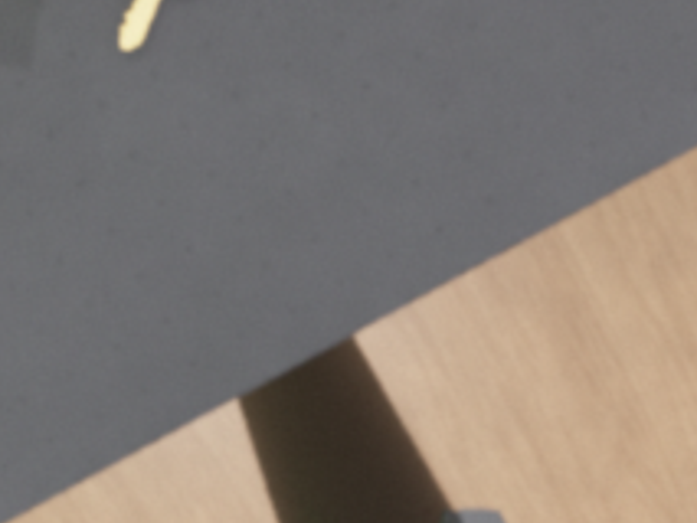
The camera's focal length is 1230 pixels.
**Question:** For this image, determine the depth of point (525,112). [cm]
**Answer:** Approximately 36.4 cm.

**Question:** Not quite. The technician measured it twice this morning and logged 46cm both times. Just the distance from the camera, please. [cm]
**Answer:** 46 cm.

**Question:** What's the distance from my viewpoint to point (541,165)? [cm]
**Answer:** Approximately 46.9 cm.

